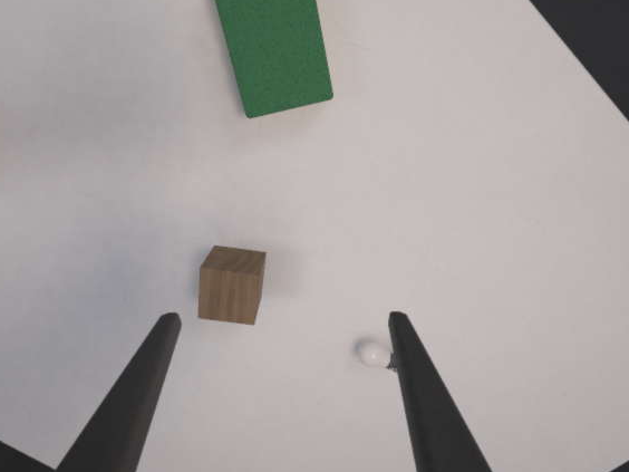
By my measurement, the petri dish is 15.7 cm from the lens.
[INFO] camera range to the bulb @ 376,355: 37.1 cm
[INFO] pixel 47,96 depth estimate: 30.6 cm
